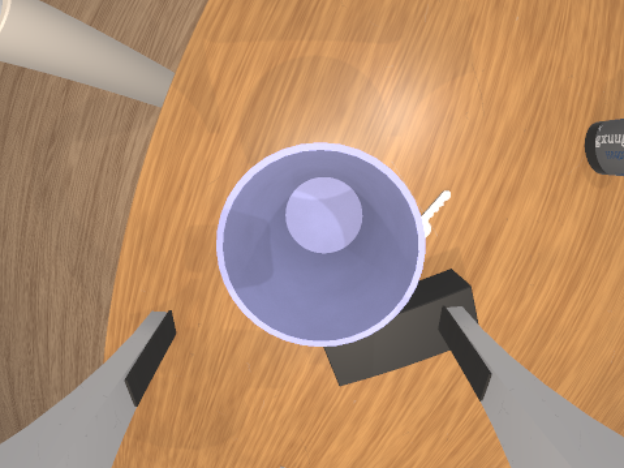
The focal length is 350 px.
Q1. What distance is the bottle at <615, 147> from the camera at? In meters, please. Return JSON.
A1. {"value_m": 0.192}

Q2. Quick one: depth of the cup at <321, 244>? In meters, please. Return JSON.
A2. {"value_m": 0.256}

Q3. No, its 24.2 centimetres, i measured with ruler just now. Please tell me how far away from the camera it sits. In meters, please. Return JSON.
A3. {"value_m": 0.242}

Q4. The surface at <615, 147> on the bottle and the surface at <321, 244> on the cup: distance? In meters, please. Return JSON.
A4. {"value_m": 0.239}

